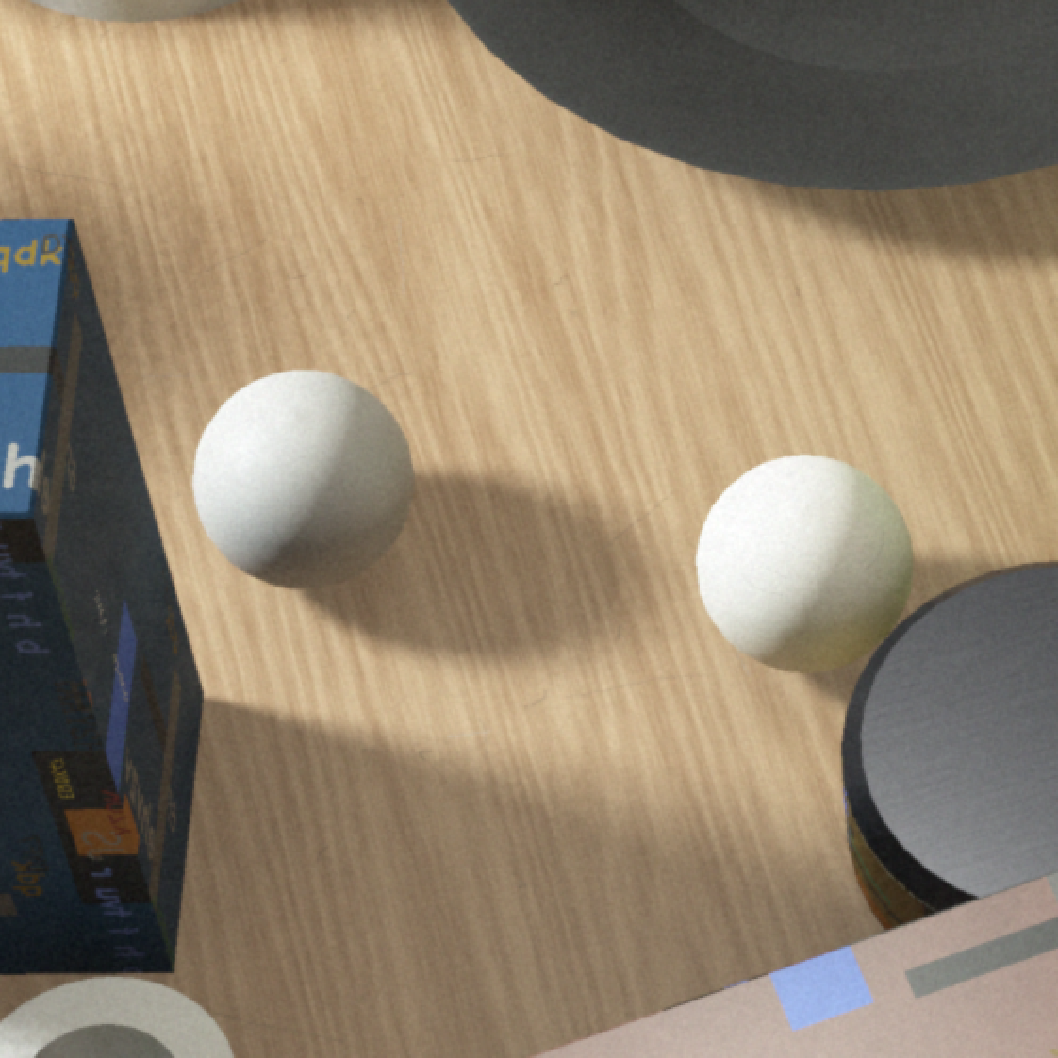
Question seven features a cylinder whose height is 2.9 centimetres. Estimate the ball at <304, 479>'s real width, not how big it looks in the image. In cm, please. 4.3 cm.
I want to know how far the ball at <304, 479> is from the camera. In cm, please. 102.1 cm.
